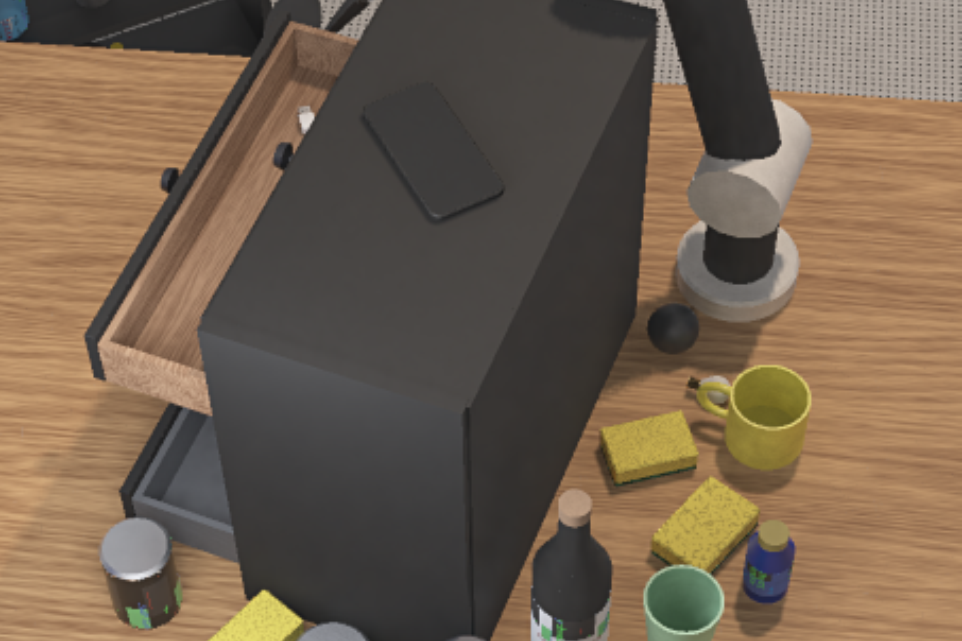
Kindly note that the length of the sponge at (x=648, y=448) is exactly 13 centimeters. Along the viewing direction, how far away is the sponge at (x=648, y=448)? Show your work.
Actual span ≈ 13.0 cm (as stated)
Edge pixels: (605, 458), (692, 438)
Span in pixels = √((692 − 605)² + (458 − 438)²) = 89 px
Focal length ≈ 2340 px
Distance from the camera = focal length × actual span / span in pixels = 2340 × 13.0 / 89 = 341.8 cm
